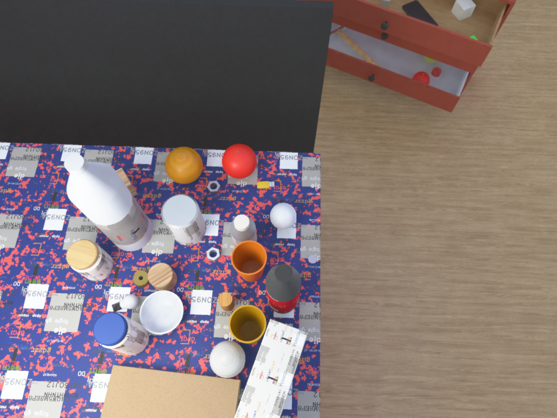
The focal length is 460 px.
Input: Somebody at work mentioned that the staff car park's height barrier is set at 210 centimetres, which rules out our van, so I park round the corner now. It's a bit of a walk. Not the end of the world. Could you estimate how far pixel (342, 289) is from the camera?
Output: about 175.7 centimetres
